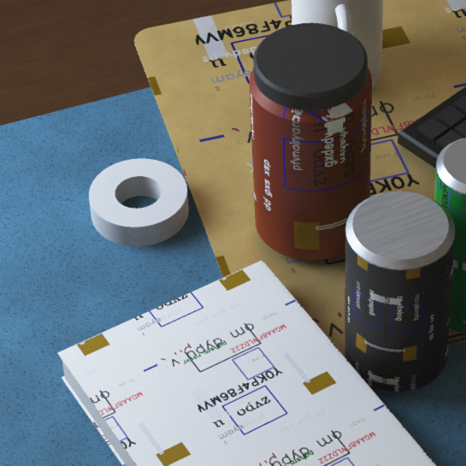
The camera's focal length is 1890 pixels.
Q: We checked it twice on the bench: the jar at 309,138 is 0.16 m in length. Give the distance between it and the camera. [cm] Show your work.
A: True size = 16.0 cm, as given
Endpoints: (310, 23), (310, 260)
Size in the image = 260 - 23 = 237 px
Depth = focal length × true size / size in the image = 1890 × 16.0 / 237 = 127.6 cm
